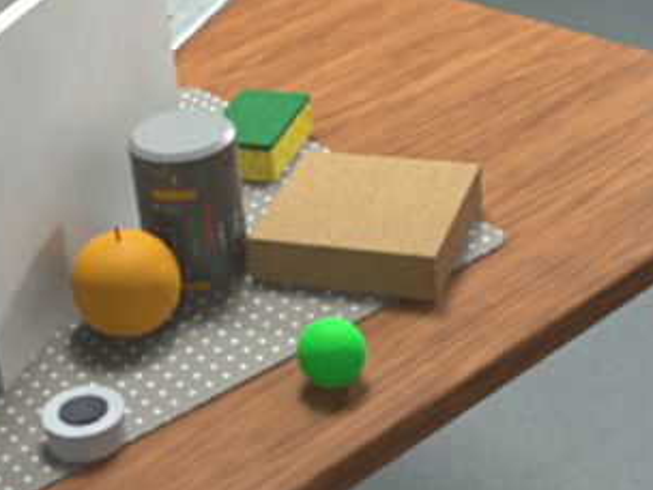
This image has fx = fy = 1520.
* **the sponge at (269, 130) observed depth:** 1181 mm
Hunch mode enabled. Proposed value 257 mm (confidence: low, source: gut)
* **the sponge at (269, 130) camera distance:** 1181 mm
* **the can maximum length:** 126 mm
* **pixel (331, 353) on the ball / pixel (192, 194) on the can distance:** 158 mm
